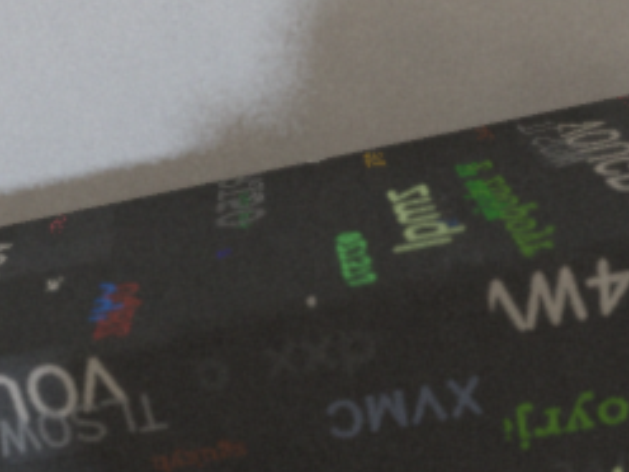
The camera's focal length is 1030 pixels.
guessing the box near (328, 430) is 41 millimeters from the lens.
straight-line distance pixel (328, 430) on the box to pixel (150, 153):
42 millimeters.
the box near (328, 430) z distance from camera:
84 millimeters.
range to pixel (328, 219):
95 millimeters.
